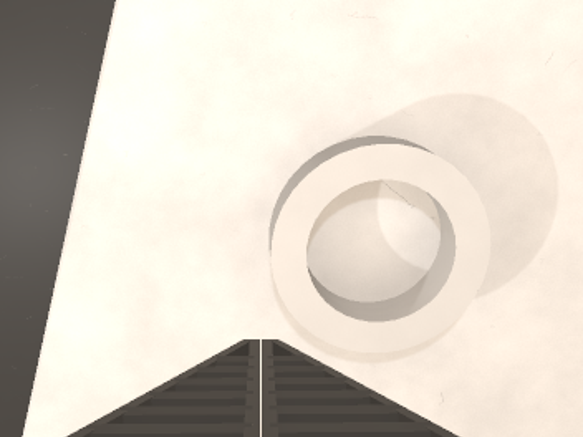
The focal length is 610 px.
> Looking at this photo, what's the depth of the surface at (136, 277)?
0.329 m.
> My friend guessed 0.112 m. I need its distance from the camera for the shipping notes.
0.329 m.
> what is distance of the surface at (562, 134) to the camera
0.324 m.
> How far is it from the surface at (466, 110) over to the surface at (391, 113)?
0.039 m.
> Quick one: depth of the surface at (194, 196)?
0.318 m.
